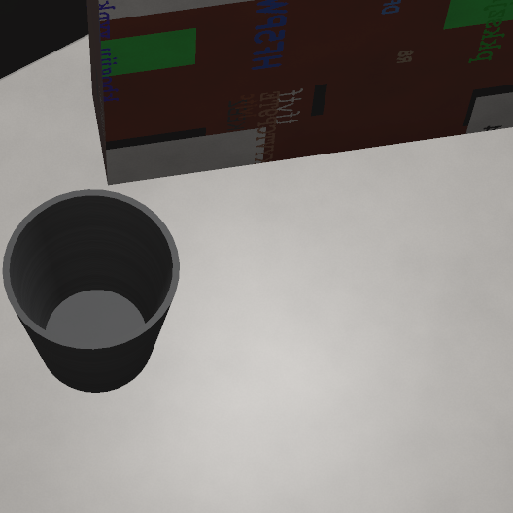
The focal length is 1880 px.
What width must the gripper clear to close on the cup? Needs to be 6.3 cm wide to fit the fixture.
7.6 cm.

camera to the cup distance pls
88.6 cm.

